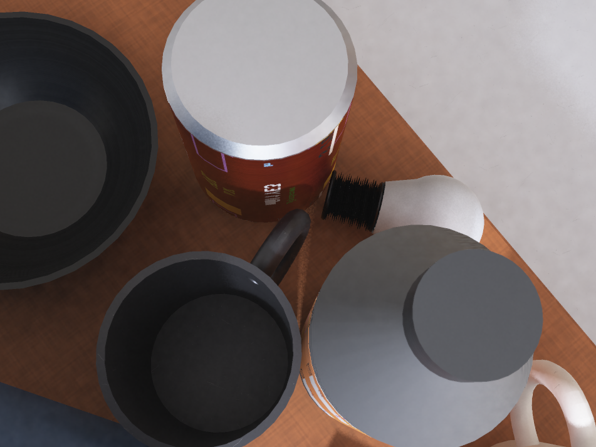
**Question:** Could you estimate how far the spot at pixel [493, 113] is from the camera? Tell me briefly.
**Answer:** 110 cm.

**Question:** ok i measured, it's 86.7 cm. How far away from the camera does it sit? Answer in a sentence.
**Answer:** That's 86.7 cm.

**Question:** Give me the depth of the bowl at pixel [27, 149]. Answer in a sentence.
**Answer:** It's 29 cm away.

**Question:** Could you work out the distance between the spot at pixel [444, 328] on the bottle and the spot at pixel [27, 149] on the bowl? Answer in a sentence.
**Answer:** I get 21.7 cm.

